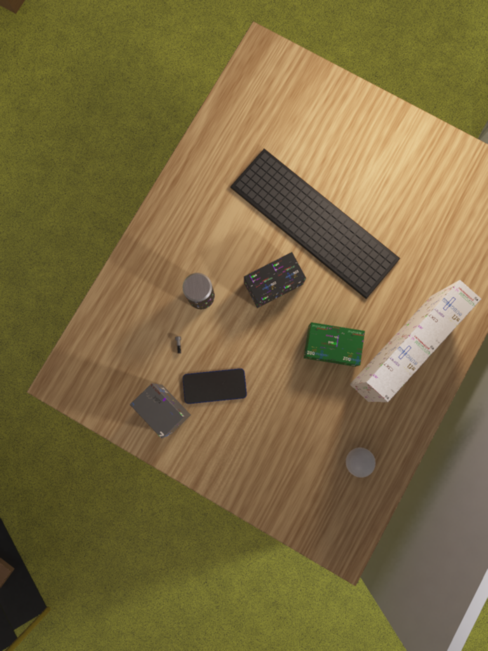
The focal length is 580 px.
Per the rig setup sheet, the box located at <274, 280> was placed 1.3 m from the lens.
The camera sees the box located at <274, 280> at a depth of 1.3 m.
